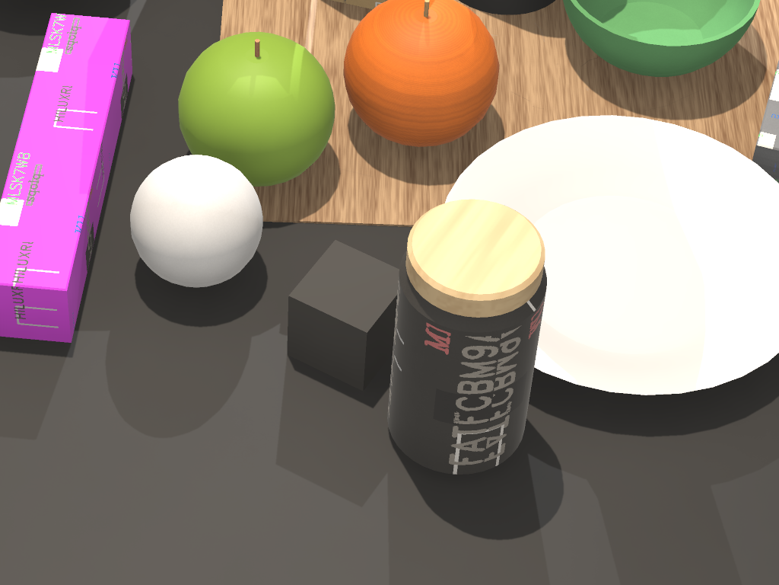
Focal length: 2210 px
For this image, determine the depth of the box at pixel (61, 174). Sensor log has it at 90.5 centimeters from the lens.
90.5 centimeters.
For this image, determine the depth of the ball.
The depth is 87.2 centimeters.
